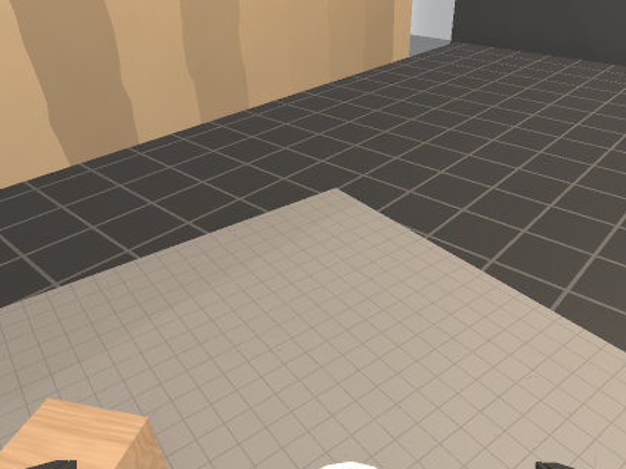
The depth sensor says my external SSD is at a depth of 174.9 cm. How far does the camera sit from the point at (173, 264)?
About 37.7 cm.
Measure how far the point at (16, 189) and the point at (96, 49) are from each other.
About 24 cm.
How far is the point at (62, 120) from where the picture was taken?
About 64.9 cm.
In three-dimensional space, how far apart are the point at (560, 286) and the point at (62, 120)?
About 60.5 cm.
